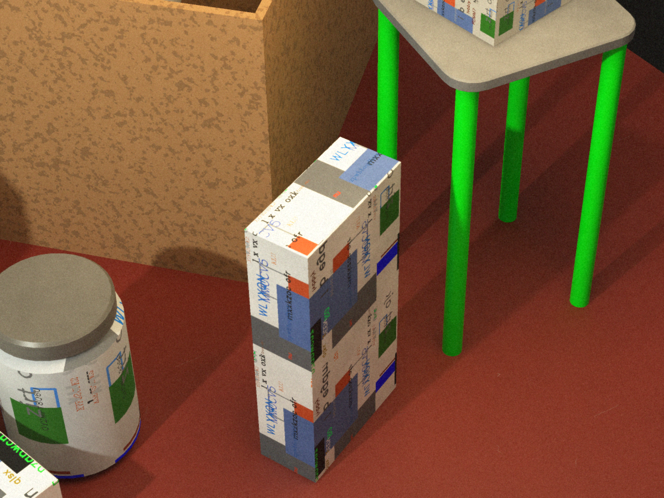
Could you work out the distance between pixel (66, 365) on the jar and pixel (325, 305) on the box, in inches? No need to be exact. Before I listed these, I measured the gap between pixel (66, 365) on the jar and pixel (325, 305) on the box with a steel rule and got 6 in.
6 in

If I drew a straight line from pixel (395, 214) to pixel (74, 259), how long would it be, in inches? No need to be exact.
8 in

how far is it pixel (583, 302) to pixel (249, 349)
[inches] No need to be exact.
9 in

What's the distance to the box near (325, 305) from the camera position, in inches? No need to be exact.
33 in

